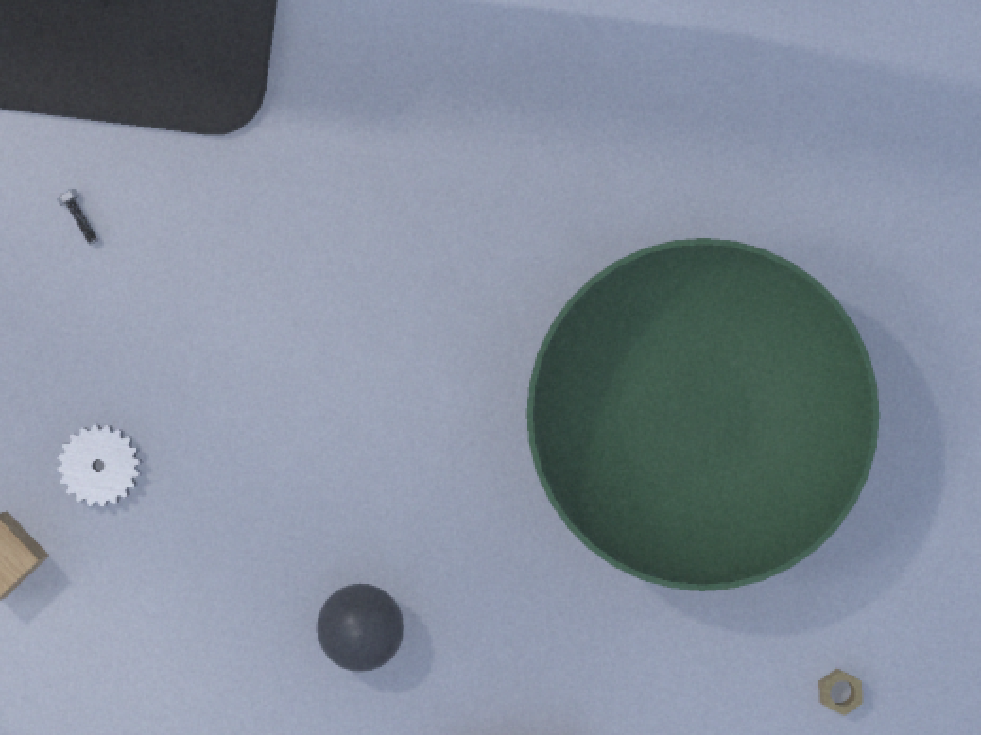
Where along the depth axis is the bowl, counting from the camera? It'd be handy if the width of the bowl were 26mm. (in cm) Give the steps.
Real size ≈ 16.5 cm
Edges: (528, 414), (877, 414)
Apparent size = 877 - 528 = 349 px
Focal length ≈ 1910 px
Depth = focal length × real size / apparent size = 1910 × 16.5 / 349 = 90.3 cm
